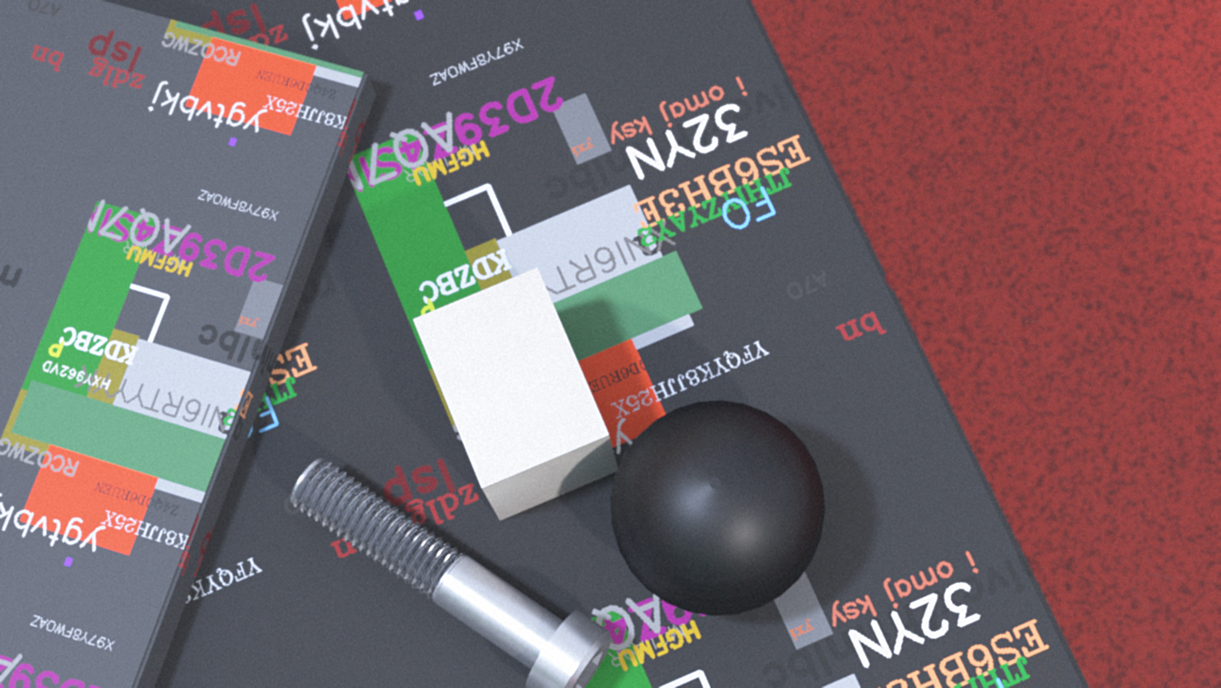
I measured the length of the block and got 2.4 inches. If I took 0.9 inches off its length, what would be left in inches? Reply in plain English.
It works out to 1.5 inches.

